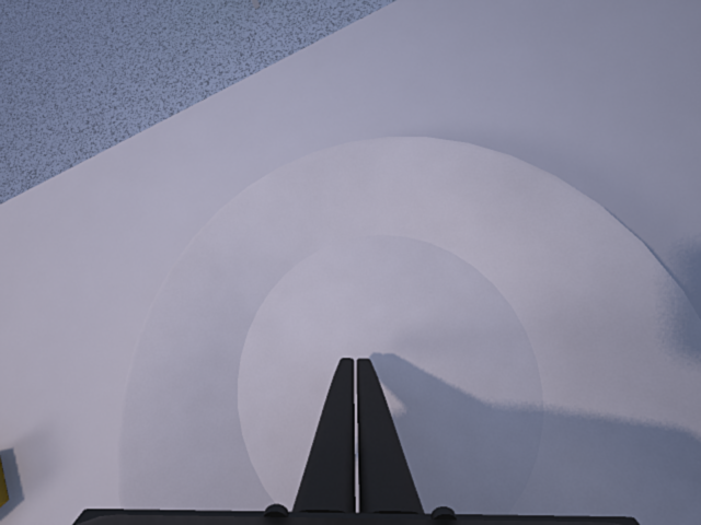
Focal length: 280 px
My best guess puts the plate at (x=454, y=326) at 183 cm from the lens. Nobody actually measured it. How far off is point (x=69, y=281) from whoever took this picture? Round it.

20 cm

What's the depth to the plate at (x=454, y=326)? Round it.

14 cm

